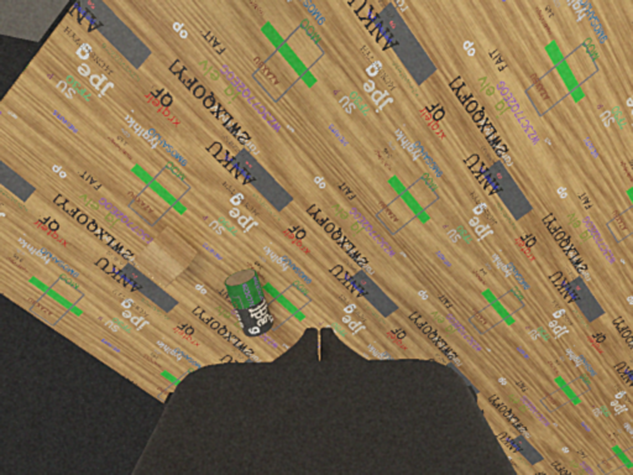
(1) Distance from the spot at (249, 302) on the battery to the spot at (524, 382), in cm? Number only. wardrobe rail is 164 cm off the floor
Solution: 35.6
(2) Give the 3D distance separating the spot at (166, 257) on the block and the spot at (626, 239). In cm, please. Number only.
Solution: 45.9
